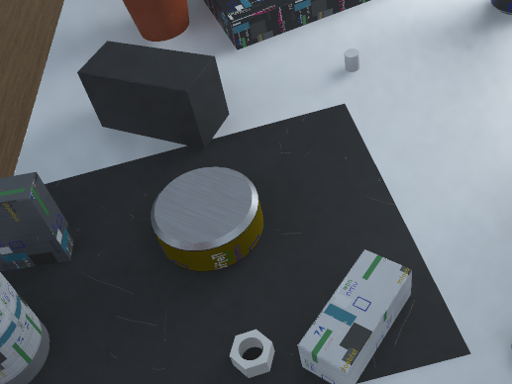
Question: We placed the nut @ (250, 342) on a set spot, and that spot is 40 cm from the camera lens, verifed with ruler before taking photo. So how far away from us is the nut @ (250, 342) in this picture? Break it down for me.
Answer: Depth ≈ 40.0 cm (given)
So the depth is 40.0 cm.
